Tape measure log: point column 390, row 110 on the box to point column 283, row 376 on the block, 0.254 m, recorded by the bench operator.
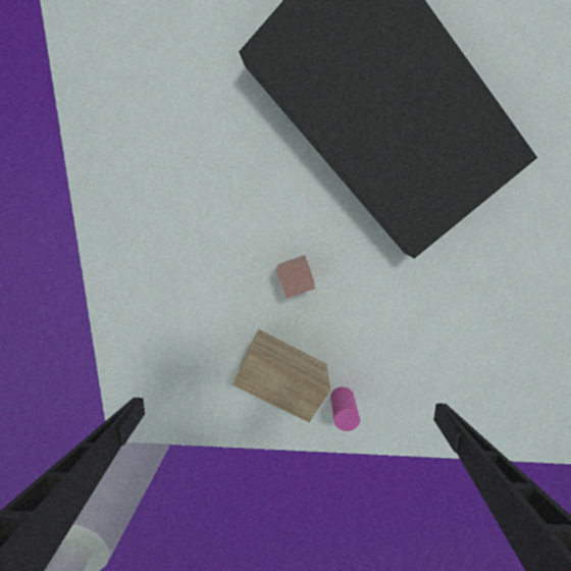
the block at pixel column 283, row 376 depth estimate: 0.31 m
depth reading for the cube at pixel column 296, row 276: 0.306 m
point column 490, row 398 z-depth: 0.363 m
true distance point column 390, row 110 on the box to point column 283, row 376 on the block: 0.254 m
